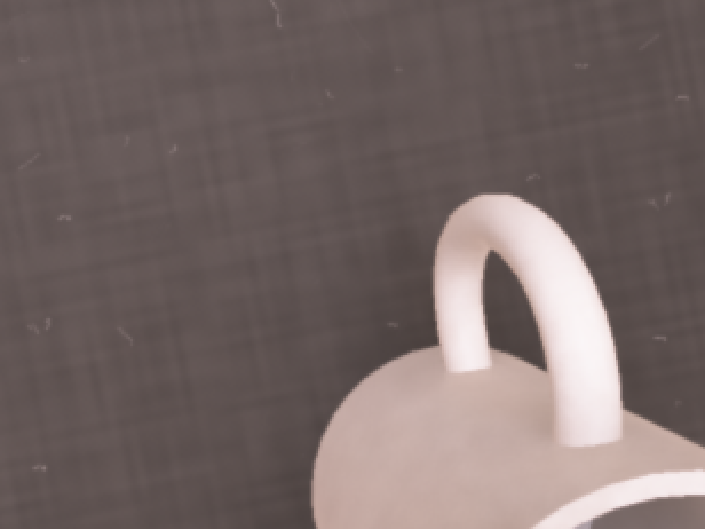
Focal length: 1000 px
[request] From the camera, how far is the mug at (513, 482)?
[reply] ~14.9 centimeters
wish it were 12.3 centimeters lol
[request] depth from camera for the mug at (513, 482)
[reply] ~14.9 centimeters
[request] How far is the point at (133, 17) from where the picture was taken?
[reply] ~22.8 centimeters
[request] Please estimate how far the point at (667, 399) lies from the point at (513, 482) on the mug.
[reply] ~11.9 centimeters
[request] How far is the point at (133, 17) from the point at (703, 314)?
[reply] ~15.6 centimeters
